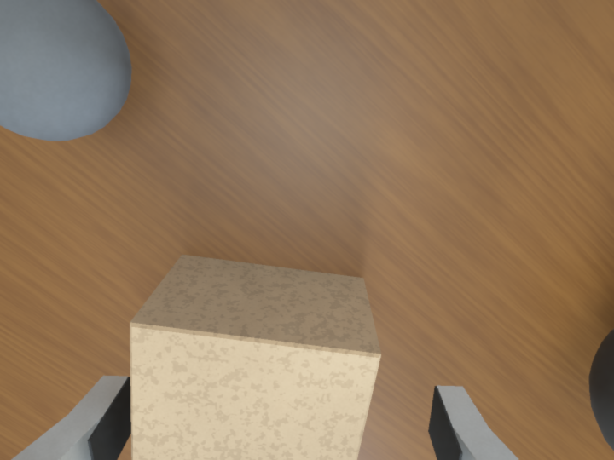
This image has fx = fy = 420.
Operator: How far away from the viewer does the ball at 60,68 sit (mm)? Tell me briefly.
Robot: The ball at 60,68 sits about 100 millimeters away.
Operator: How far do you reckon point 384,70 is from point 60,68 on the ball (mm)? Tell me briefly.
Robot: Somewhere around 91 millimeters.
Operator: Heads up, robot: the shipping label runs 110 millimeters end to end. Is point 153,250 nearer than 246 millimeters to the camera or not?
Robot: Yes.
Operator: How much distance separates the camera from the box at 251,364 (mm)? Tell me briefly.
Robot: Close to 115 millimeters.
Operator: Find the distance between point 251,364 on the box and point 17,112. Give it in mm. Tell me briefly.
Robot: 87 millimeters
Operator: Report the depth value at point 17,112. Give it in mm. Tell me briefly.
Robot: Looks like 103 millimeters.
